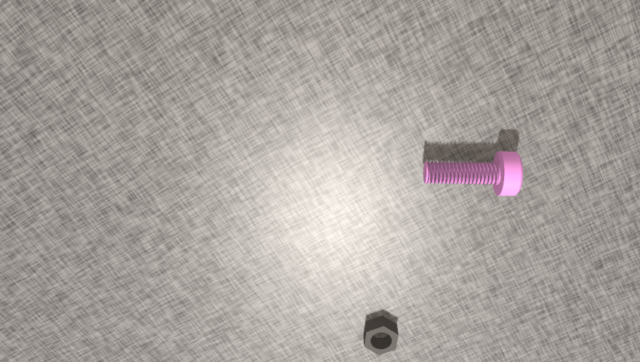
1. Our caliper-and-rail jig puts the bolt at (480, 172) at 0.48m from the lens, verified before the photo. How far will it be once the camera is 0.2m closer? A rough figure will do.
That comes to 0.28m.
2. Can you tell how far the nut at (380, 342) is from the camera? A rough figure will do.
0.58m.
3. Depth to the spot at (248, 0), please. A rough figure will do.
It's 0.45m away.
